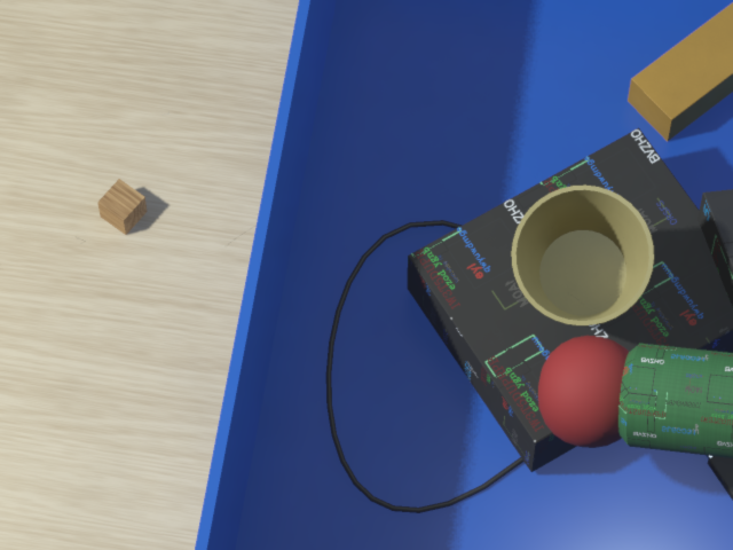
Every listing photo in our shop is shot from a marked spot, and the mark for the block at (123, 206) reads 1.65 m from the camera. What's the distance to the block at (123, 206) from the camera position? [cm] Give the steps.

Distance from the camera: about 165.0 cm, as given
There's nothing to calculate: the depth is 165.0 cm.
